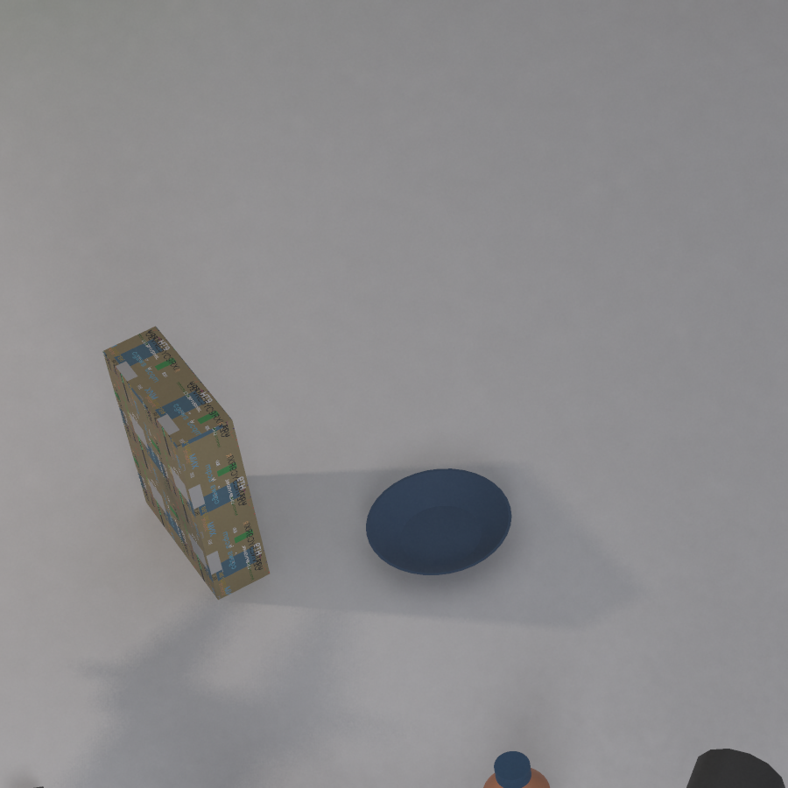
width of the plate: 14 centimeters
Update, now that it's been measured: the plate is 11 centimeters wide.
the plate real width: 11 centimeters
